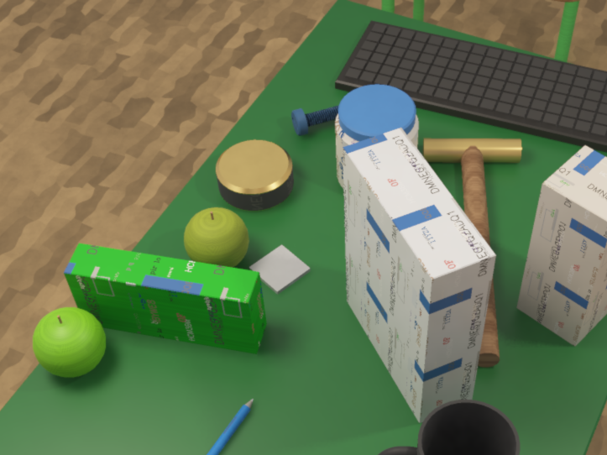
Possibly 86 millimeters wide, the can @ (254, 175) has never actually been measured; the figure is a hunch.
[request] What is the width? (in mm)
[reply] 83 millimeters
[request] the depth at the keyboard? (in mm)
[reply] 1157 millimeters
